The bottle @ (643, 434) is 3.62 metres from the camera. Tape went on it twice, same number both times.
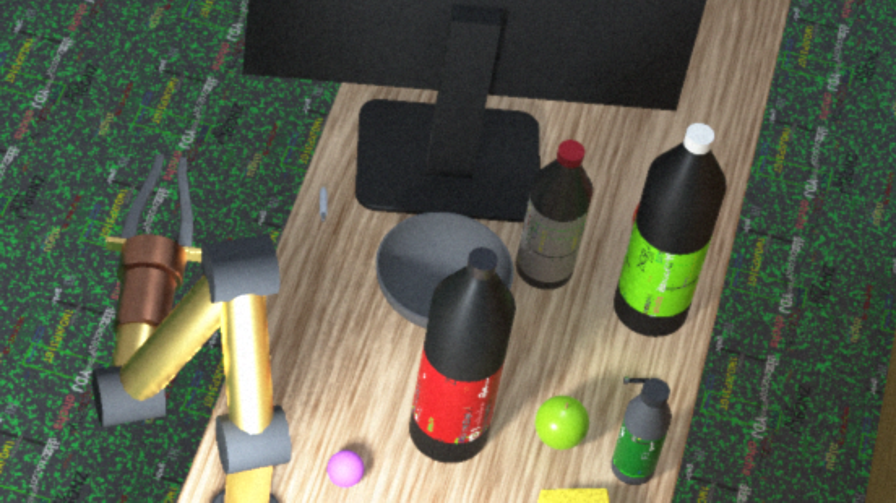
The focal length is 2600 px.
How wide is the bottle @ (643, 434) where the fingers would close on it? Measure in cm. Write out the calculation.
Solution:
Depth ~ 362.0 cm (your figure)
Endpoints: (623, 425), (664, 438)
Size in the image = sqrt((664 - 623)**2 + (438 - 425)**2) = 43 px
Physical size = depth * size in the image / focal length = 362.0 * 43 / 2600 = 6.0 cm
